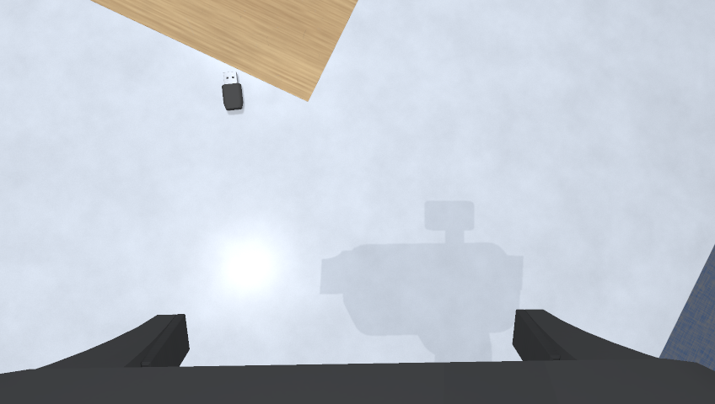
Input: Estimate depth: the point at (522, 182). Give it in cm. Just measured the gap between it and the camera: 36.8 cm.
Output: 36.8 centimetres
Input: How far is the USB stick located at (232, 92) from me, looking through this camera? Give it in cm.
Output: around 35.3 centimetres
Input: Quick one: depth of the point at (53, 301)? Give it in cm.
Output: around 33.3 centimetres
